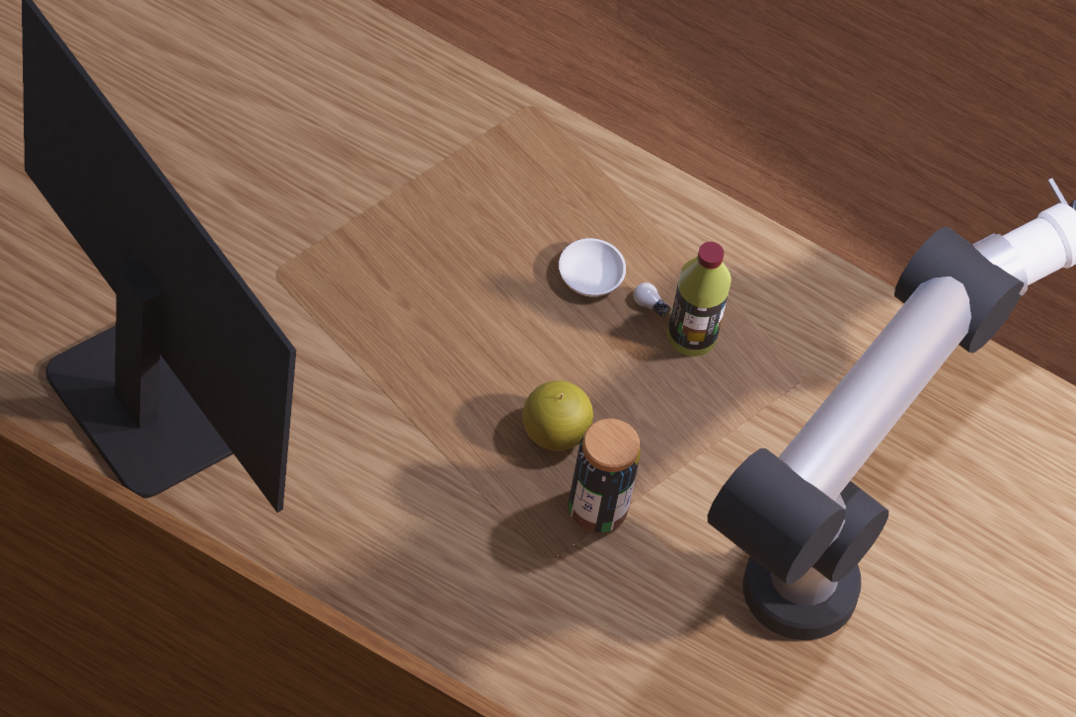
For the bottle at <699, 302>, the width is 0.06 meters.
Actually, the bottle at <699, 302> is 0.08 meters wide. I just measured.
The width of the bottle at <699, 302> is 0.08 meters.
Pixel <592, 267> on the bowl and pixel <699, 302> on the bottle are 0.27 meters apart.
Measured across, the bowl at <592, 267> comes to 0.11 meters.
